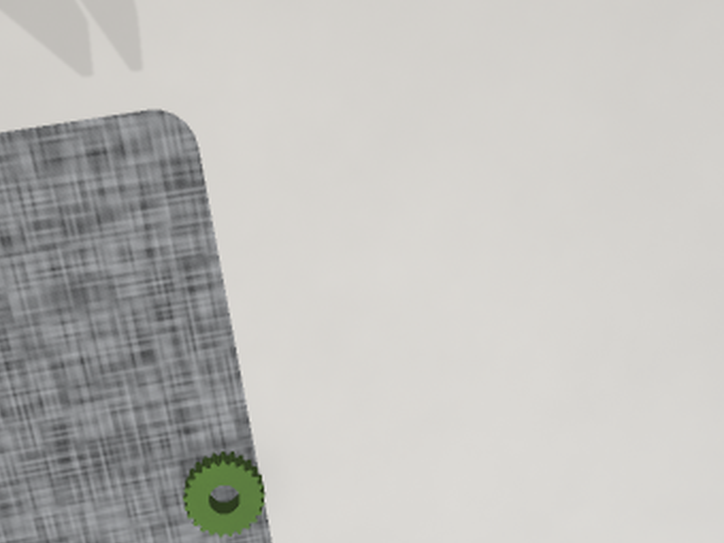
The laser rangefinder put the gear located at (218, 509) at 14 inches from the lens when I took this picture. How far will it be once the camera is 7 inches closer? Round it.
7 inches
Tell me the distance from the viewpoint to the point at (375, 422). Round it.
15 inches
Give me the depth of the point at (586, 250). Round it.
16 inches
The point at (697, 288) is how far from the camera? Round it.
16 inches
